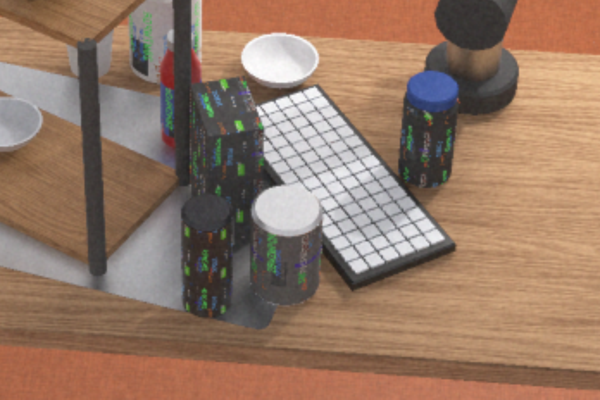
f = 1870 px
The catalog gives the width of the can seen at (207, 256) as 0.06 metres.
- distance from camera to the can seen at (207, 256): 2.23 metres
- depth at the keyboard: 2.45 metres
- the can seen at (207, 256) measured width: 0.06 metres
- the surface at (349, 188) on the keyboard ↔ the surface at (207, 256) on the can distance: 0.3 metres
